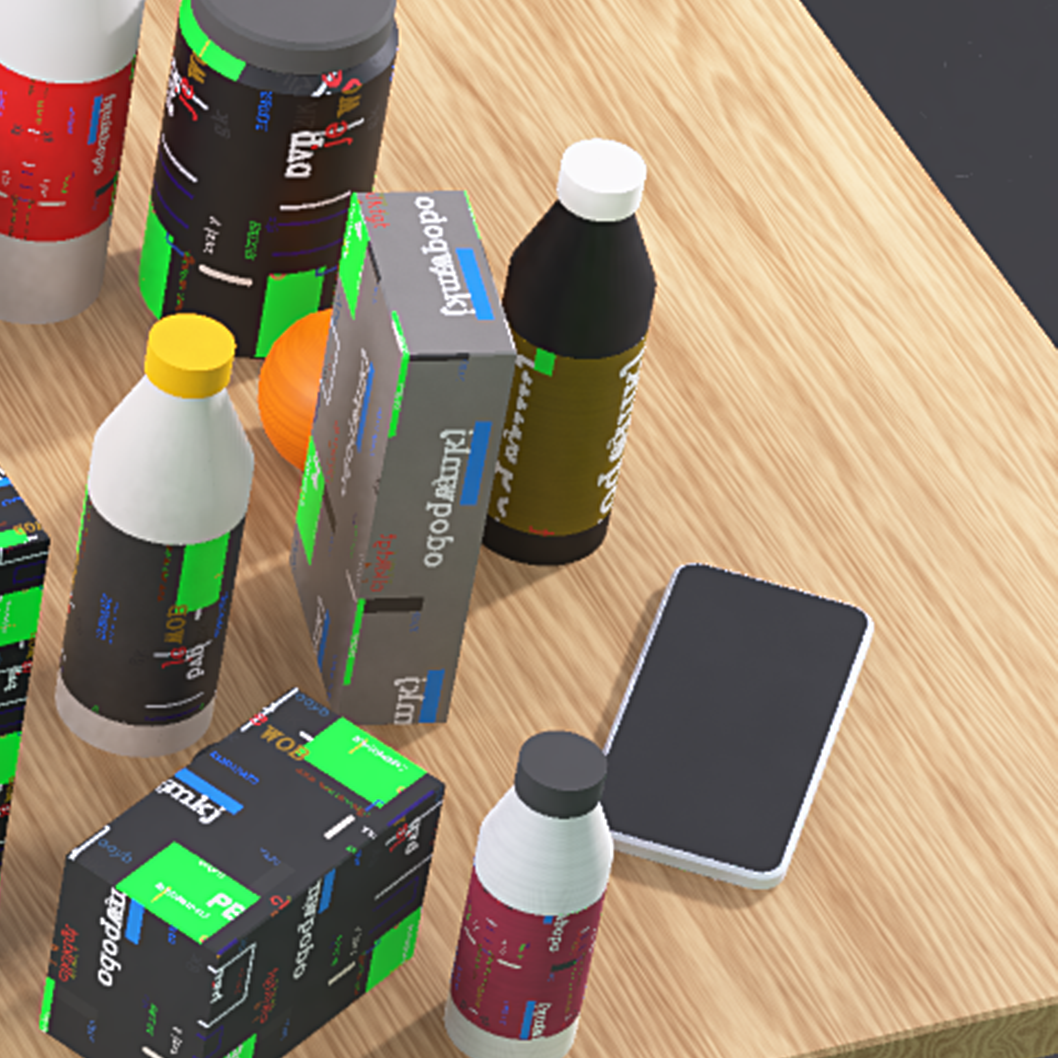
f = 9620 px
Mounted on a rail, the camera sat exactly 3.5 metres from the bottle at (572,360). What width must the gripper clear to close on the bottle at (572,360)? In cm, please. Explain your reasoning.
Depth = 350.0 cm (as stated)
Opposite edges: (514, 342), (641, 366)
Size in pixels = sqrt((641 - 514)**2 + (366 - 342)**2) = 129 px
Actual size = depth * size in pixels / focal length = 350.0 * 129 / 9620 = 4.7 cm
